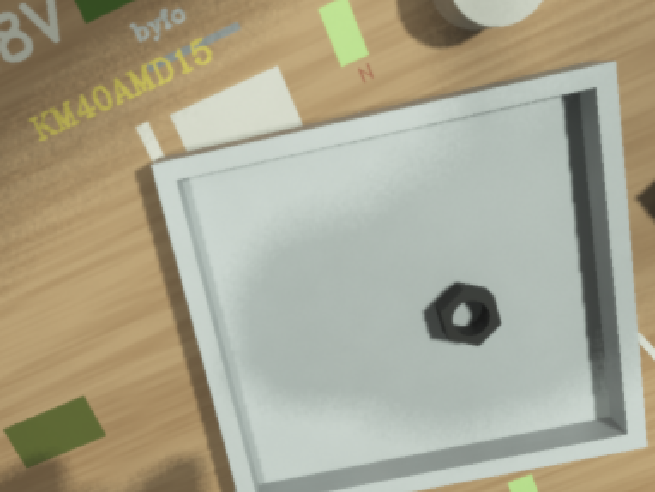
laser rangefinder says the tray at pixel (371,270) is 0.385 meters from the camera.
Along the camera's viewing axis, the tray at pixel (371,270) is 0.385 meters out.
